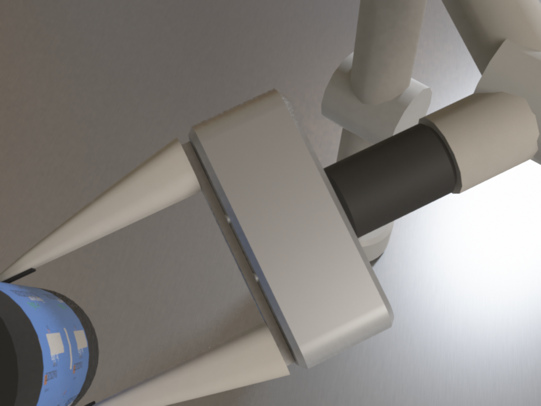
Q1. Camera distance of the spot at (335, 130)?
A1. 896 millimetres

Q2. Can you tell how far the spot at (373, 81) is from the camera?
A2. 622 millimetres

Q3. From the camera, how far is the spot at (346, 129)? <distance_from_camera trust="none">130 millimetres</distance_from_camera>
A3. 683 millimetres

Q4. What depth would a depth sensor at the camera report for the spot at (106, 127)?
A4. 874 millimetres

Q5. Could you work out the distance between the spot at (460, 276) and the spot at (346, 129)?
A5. 199 millimetres

